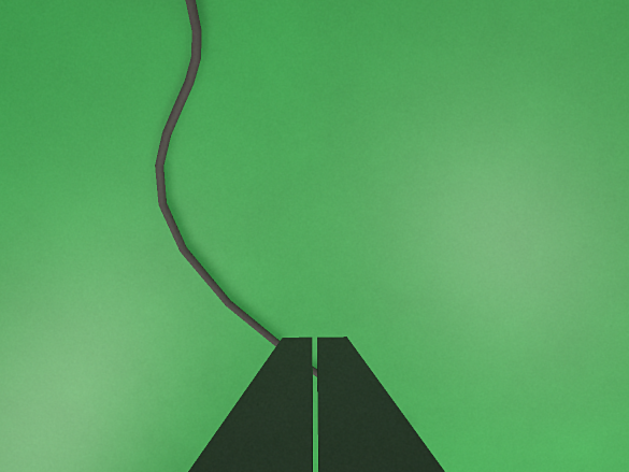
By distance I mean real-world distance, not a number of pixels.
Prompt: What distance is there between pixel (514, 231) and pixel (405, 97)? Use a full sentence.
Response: Between pixel (514, 231) and pixel (405, 97), the distance is 3.1 inches.

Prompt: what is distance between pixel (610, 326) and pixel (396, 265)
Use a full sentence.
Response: The straight-line distance between pixel (610, 326) and pixel (396, 265) is 4.4 inches.

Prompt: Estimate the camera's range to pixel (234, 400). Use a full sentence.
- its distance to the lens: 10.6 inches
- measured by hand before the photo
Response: Pixel (234, 400) is at a depth of 10.6 inches.

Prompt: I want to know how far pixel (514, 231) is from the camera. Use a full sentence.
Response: In camera coordinates, pixel (514, 231) has a depth of 8.4 inches.

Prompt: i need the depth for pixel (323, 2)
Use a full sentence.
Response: In camera coordinates, pixel (323, 2) has a depth of 6.8 inches.

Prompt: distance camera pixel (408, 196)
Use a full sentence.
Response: The depth at pixel (408, 196) is 8.1 inches.

